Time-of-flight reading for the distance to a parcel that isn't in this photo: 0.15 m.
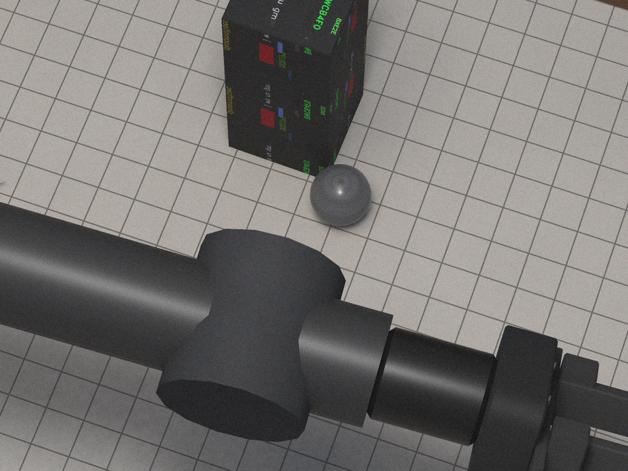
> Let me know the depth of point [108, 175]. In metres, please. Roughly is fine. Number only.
1.5
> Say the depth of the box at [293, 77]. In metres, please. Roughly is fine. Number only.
1.4
